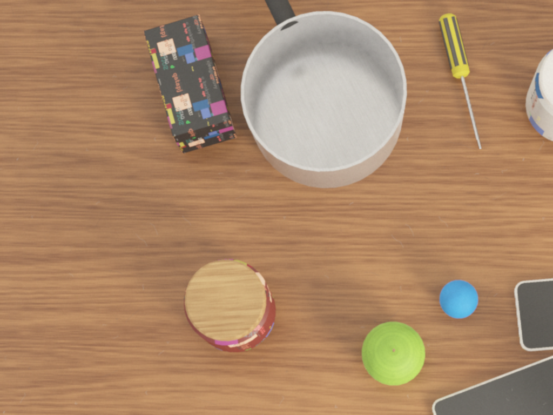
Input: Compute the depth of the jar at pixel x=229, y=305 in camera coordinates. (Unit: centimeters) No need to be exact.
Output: 137 cm
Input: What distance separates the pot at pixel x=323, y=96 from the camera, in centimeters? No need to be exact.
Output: 151 cm
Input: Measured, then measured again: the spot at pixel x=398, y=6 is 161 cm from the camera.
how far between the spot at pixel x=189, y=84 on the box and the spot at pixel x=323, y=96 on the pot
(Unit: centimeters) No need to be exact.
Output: 16 cm
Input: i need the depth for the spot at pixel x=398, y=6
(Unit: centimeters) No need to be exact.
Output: 161 cm
